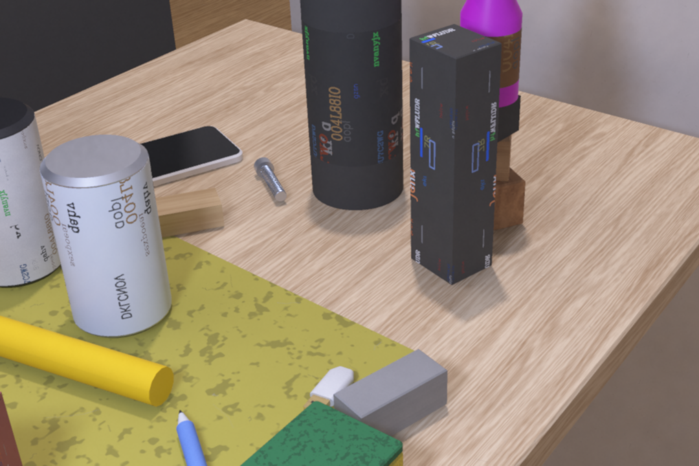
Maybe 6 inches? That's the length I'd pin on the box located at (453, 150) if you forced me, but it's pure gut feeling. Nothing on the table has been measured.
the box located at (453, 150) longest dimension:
7 inches.
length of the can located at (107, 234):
5 inches.
